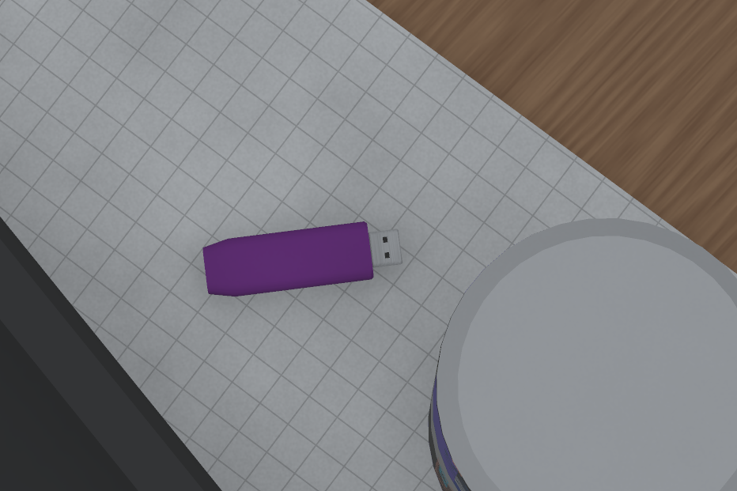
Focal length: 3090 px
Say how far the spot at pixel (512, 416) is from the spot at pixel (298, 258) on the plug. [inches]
5.1
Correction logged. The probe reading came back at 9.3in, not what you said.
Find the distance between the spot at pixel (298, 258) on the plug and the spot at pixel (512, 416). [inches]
9.3
